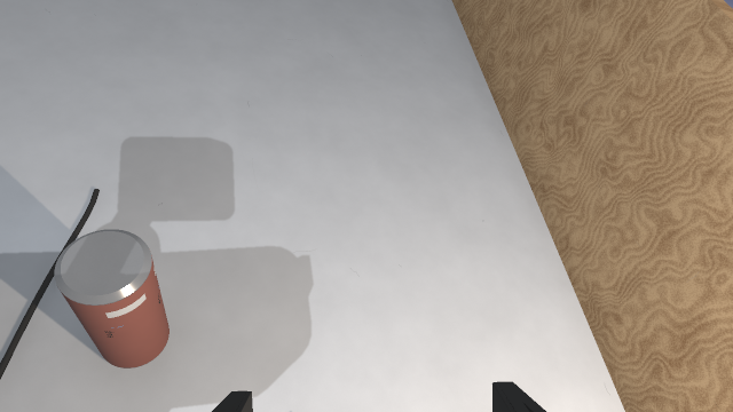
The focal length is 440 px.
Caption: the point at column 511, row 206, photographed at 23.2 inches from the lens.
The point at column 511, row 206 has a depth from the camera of 23.2 inches.
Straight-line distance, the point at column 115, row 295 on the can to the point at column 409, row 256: 12.1 inches.
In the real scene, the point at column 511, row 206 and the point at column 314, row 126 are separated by 11.1 inches, point to point.
